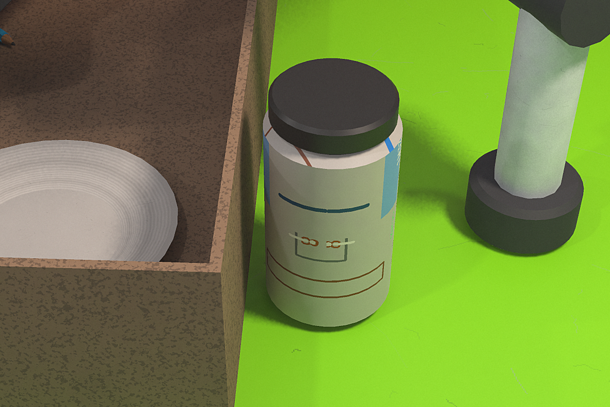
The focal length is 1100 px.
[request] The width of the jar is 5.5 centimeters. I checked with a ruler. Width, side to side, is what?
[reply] 5.5 centimeters
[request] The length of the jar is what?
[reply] approx. 11.8 centimeters
